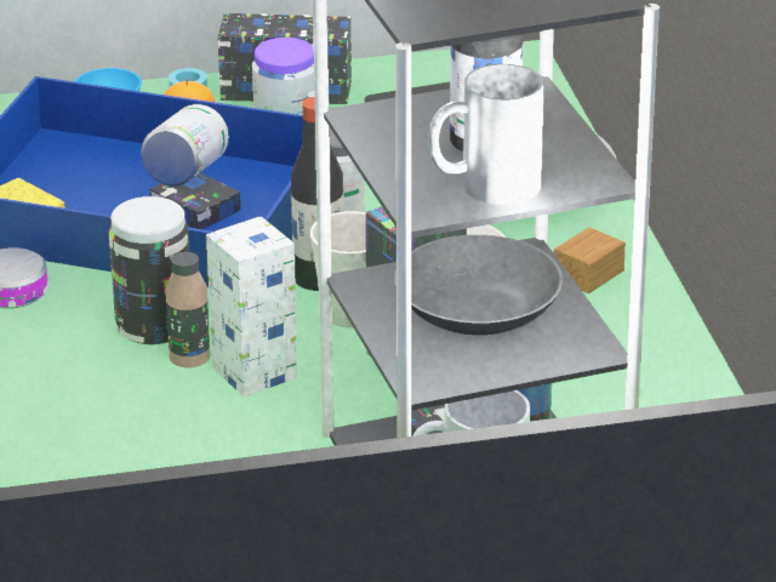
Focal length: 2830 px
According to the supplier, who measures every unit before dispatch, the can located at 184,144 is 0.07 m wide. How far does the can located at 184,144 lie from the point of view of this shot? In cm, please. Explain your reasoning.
Physical span ≈ 7.0 cm (your figure)
Edges: (167, 121), (202, 169)
Span in the image = sqrt((202 - 167)^2 + (169 - 121)^2) = 59 px
Depth = focal length * physical span / span in the image = 2830 * 7.0 / 59 = 335.8 cm
